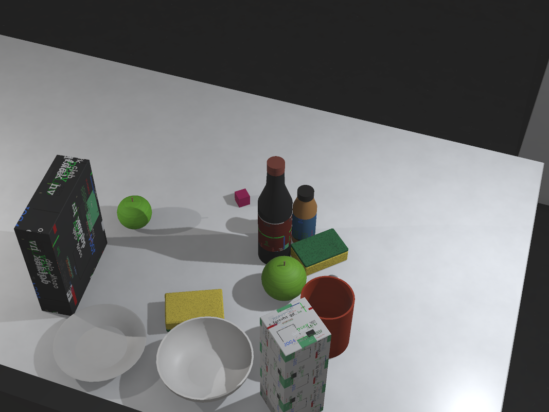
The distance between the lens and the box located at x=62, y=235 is 1.261 m.
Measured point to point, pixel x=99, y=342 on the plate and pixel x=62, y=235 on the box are 0.196 m apart.
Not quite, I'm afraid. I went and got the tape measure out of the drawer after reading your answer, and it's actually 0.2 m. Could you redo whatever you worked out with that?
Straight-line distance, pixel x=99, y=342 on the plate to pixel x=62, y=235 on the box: 0.2 m.
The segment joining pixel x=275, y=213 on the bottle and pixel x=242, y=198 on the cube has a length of 0.202 m.
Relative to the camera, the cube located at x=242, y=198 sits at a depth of 1.557 m.
